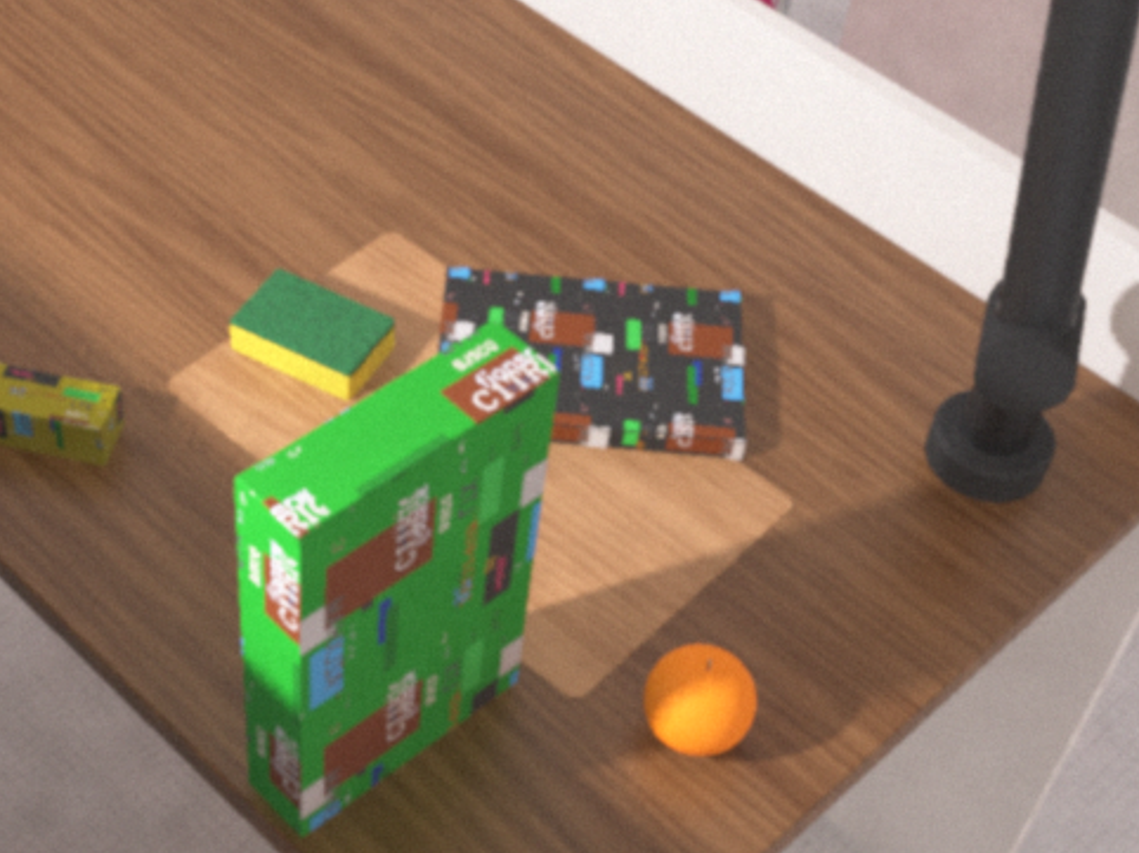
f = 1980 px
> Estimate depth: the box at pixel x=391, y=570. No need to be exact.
about 114cm
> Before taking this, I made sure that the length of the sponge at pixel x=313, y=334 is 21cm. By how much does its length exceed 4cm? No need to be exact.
17cm
